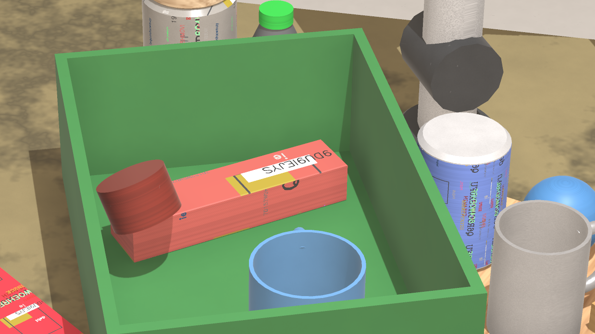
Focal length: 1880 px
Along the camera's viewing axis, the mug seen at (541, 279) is 1.38 m out.
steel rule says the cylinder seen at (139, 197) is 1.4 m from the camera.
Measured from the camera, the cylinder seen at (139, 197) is 1.4 m away.
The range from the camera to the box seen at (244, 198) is 1.49 m.
